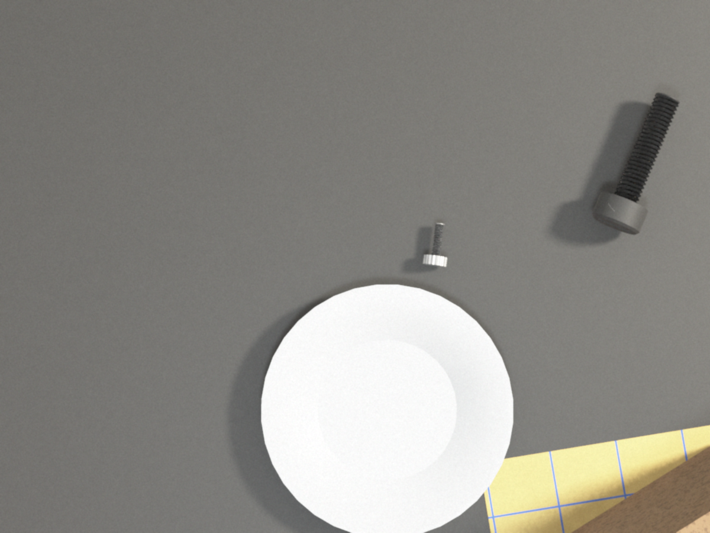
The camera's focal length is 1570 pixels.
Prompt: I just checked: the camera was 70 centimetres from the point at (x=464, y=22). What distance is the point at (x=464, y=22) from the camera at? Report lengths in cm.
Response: 70

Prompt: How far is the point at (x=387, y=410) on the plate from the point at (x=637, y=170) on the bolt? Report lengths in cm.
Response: 15.1

